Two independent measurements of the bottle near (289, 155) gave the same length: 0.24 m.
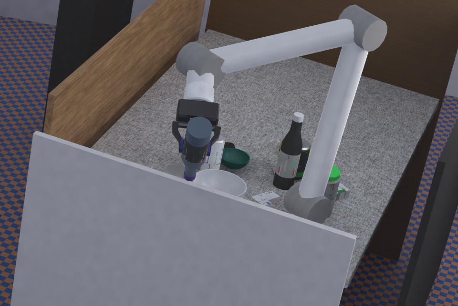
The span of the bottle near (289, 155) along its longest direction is 0.24 m.
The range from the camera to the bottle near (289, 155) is 4.13 m.
